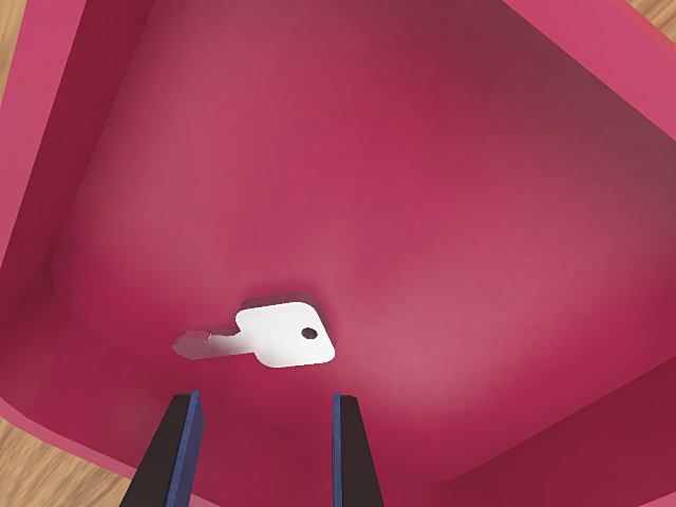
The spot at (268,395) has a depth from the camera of 6 in.
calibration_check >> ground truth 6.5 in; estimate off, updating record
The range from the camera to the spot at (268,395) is 6.5 in.
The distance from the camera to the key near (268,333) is 5.6 in.
